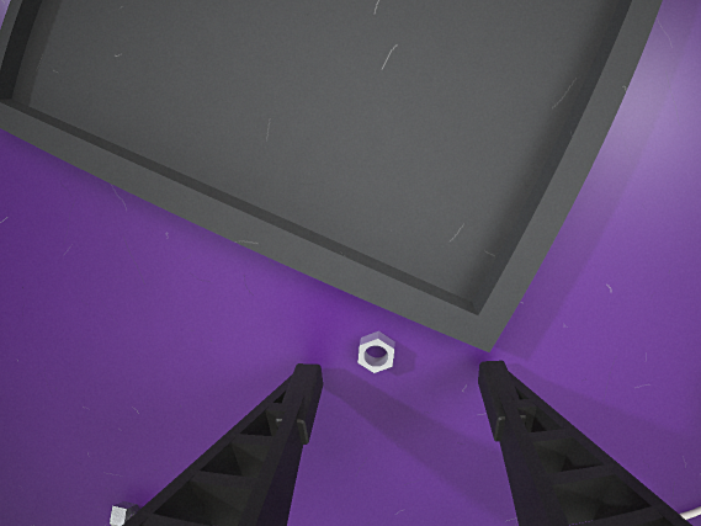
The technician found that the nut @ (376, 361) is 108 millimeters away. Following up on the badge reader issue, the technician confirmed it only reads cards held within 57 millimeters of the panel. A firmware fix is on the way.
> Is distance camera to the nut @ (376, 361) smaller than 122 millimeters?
yes
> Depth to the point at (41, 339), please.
It's 125 millimeters away.
